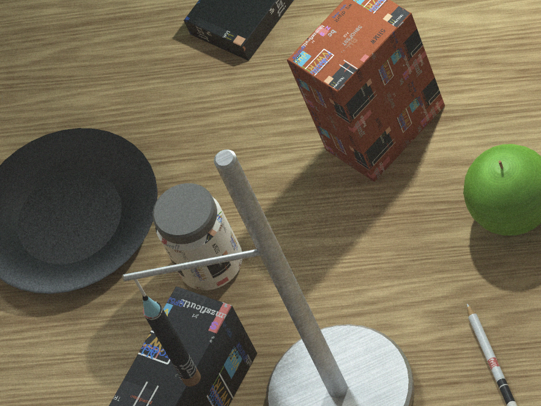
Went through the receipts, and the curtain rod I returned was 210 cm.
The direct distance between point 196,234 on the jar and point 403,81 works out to 24 cm.
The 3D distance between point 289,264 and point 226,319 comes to 14 cm.
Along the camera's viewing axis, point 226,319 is 258 cm out.
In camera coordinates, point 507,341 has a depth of 259 cm.
